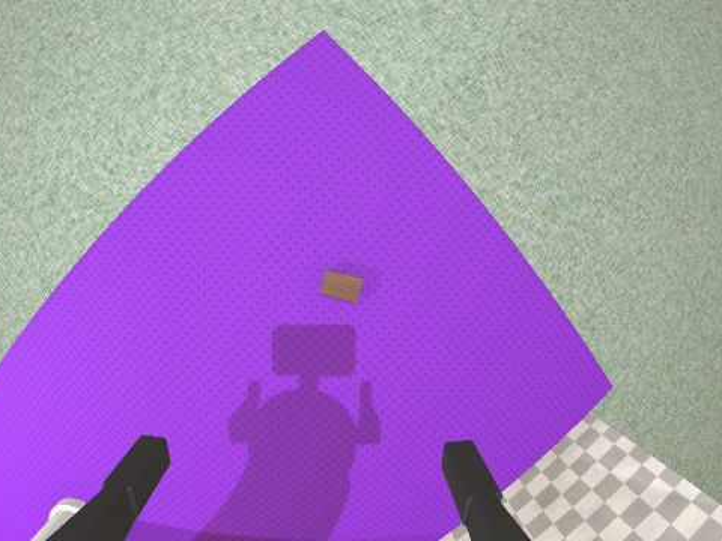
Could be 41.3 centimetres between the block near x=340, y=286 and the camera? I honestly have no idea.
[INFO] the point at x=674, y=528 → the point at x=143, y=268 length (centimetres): 70.3
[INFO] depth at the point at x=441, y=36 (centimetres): 111.7
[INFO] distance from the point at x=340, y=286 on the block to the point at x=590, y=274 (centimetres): 109.5
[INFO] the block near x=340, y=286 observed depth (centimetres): 39.5
